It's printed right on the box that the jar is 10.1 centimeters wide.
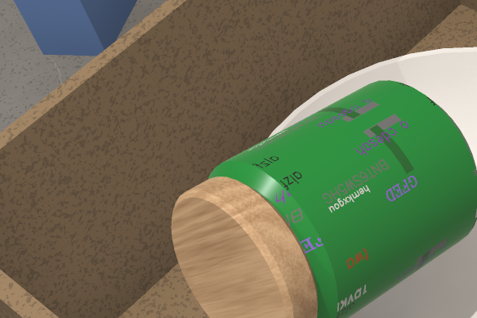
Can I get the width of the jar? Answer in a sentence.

In reality, the jar is 10.1 centimeters wide.

